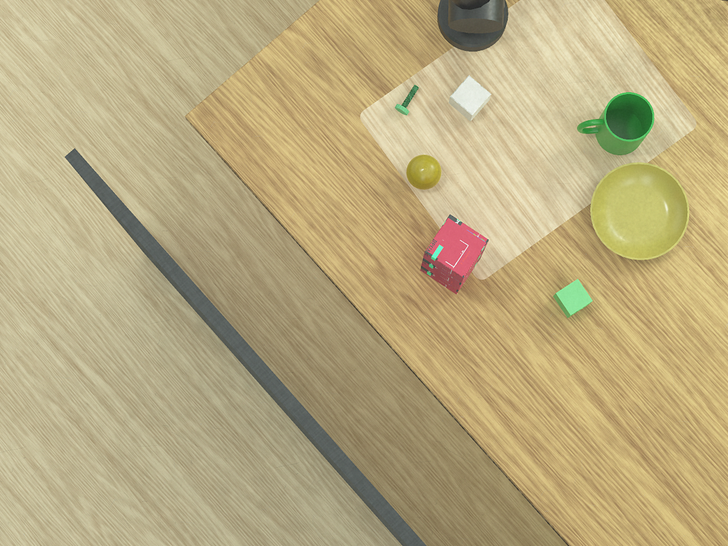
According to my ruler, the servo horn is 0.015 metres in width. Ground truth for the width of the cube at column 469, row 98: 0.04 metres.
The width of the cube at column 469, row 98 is 0.04 metres.
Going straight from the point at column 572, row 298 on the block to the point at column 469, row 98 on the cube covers 0.29 metres.
